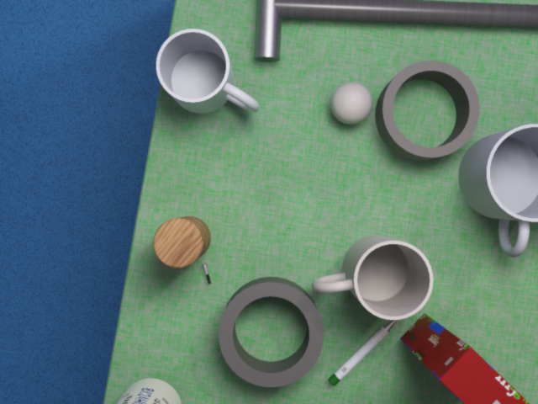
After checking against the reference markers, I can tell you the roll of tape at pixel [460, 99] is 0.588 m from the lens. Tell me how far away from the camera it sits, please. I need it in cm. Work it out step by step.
Distance from the camera: about 58.8 cm (as stated)
Answer: 58.8 cm
